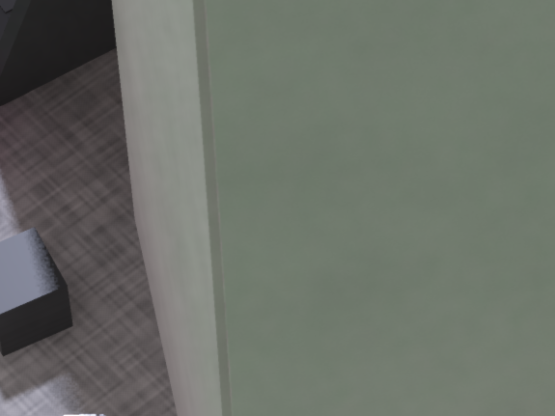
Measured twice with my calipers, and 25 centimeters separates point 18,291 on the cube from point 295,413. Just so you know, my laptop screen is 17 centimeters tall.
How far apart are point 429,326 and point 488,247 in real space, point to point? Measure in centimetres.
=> 3.8 centimeters
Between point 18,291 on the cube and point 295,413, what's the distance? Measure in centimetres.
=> 25 centimeters
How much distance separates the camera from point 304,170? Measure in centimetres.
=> 81.6 centimeters
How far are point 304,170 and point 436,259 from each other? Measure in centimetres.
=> 6.3 centimeters
